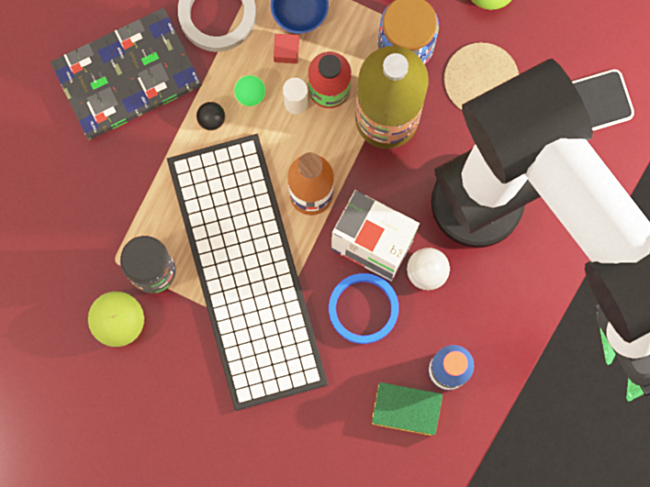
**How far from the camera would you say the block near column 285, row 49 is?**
Close to 2.51 metres.

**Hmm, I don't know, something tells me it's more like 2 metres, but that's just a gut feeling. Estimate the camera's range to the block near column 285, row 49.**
The depth is 2.51 metres.

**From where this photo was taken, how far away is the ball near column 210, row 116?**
It's about 2.49 metres away.

